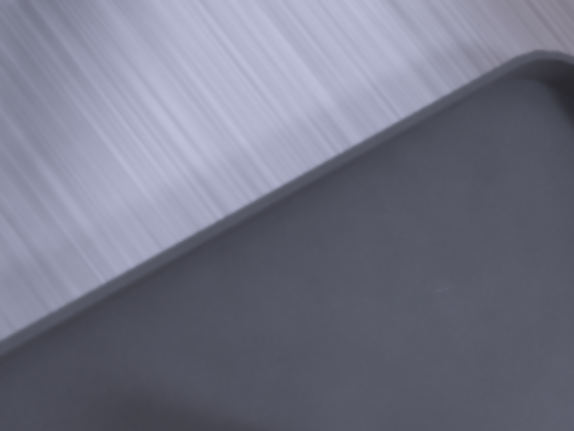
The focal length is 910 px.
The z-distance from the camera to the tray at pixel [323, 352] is 224 mm.
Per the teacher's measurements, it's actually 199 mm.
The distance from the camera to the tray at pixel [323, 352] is 199 mm.
